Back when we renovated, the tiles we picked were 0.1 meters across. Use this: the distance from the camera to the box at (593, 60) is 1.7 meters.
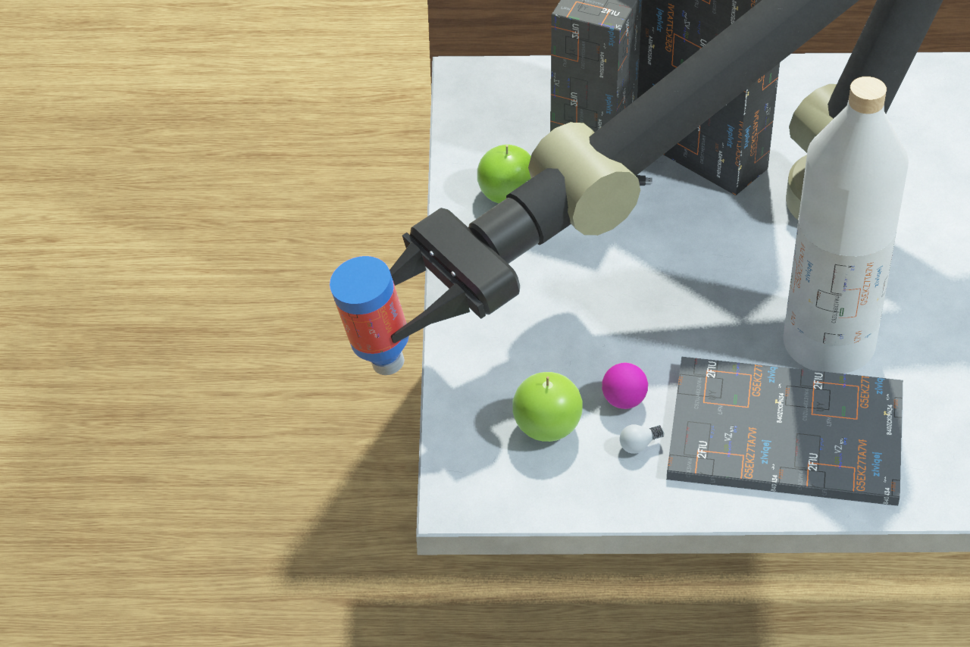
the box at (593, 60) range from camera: 1.7 meters
